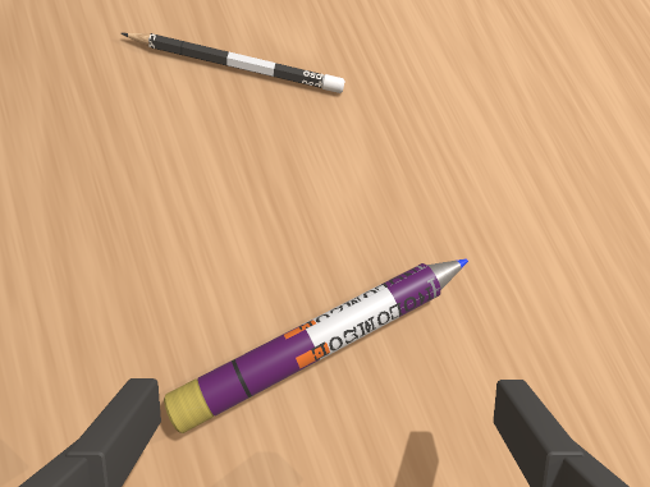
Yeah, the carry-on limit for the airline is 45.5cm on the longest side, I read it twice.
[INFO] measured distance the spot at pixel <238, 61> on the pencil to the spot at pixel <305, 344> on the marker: 13.8cm
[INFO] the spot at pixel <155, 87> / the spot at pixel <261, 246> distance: 9.3cm
